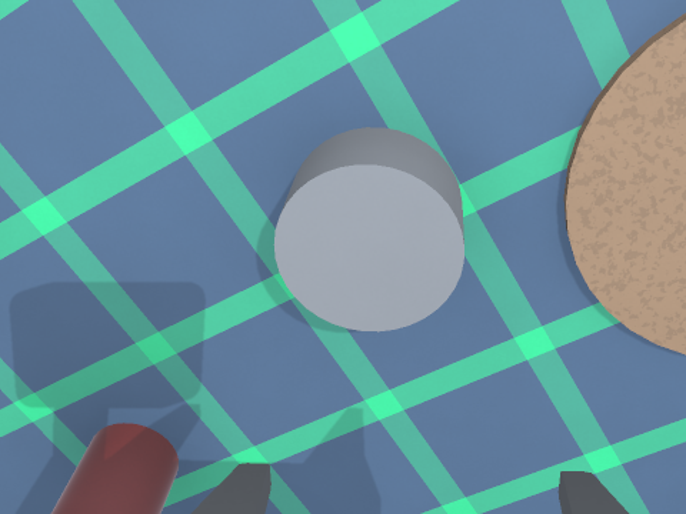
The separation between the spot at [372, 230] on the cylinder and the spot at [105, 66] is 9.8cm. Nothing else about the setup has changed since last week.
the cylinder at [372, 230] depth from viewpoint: 23.4cm
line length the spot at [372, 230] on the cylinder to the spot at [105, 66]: 9.8cm
